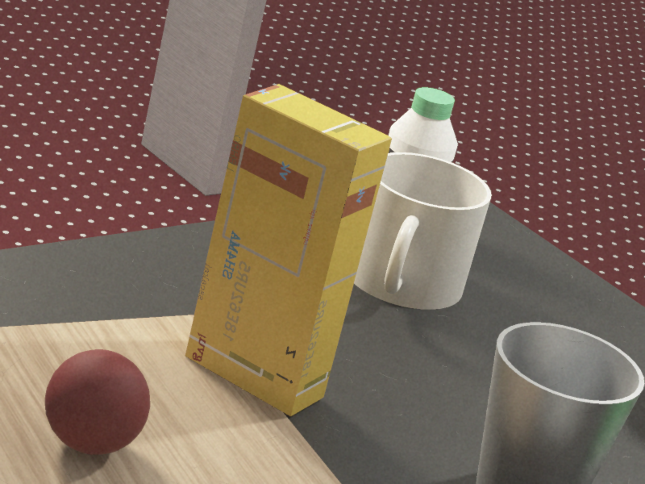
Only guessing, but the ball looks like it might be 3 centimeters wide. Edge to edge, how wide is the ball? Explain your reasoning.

Distance from the camera ~ 98.8 cm
Endpoints: (45, 402), (149, 402)
Span in pixels = 149 - 45 = 104 px
Focal length ~ 1780 px
Physical span = distance from the camera * span in pixels / focal length = 98.8 * 104 / 1780 = 5.8 cm
